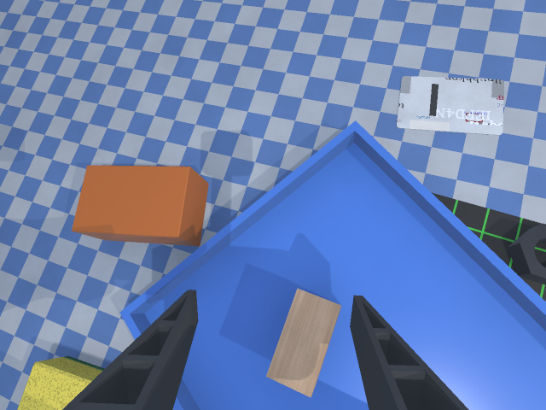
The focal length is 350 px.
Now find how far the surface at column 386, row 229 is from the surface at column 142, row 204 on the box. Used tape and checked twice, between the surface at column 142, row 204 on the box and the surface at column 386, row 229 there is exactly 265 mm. Straight line: 265 mm.
